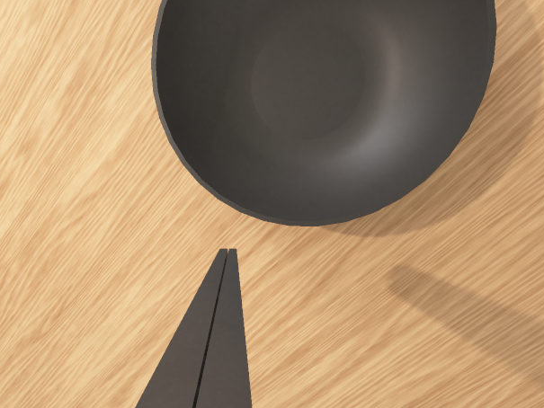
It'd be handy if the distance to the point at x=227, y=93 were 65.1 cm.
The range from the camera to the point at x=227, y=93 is 19.4 cm.
